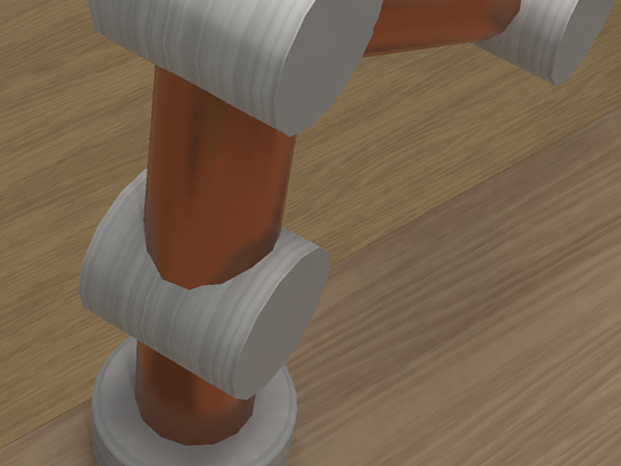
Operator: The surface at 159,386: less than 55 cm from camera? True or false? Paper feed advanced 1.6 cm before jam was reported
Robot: False
